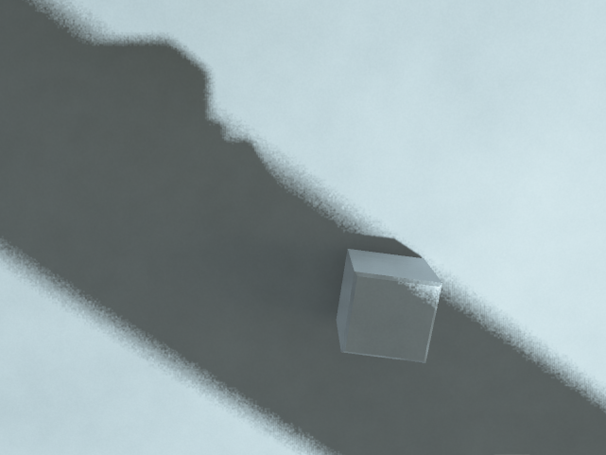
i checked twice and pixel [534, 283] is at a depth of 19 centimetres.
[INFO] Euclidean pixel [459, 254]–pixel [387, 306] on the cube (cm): 4
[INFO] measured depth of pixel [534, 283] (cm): 19
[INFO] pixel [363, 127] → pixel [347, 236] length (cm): 4
